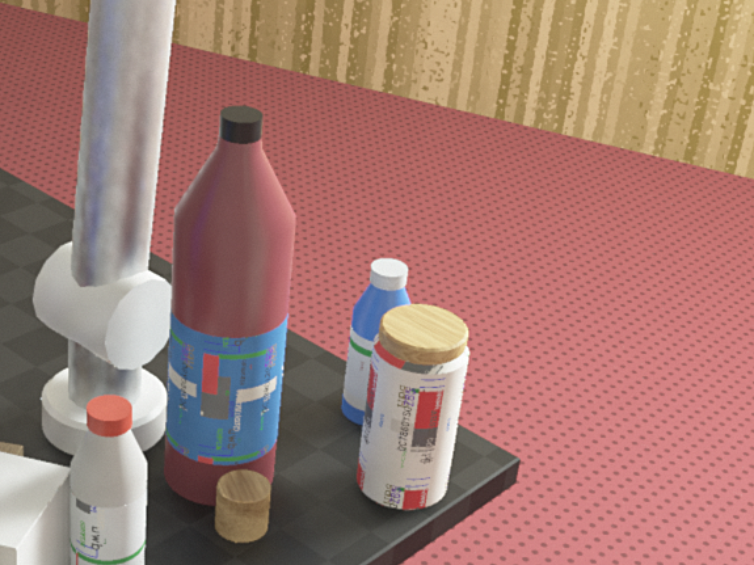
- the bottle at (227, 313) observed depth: 104 centimetres.
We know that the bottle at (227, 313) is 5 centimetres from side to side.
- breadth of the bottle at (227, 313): 5 centimetres.
